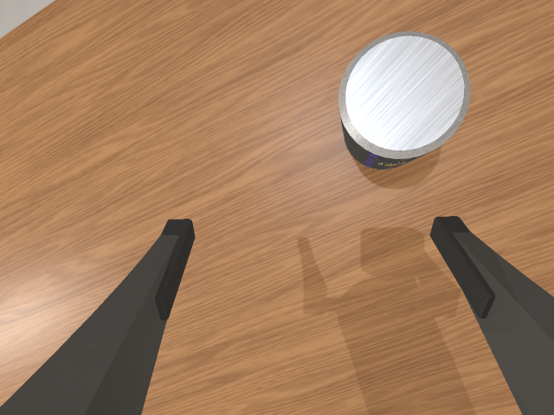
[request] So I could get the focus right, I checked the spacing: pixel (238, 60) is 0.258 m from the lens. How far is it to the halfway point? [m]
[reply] 0.129 m
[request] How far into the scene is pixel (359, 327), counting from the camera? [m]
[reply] 0.25 m
